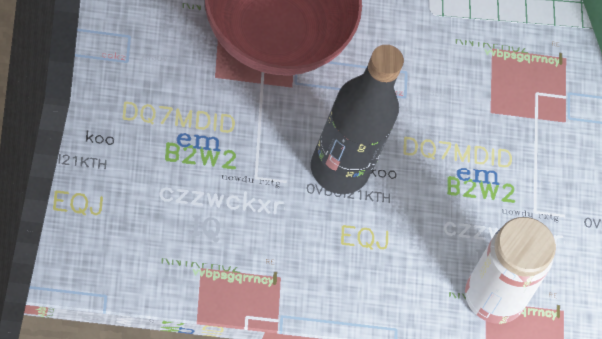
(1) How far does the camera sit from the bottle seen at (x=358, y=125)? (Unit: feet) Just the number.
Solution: 8.3
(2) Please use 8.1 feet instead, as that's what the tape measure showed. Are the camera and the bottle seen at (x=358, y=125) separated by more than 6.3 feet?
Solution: Yes.
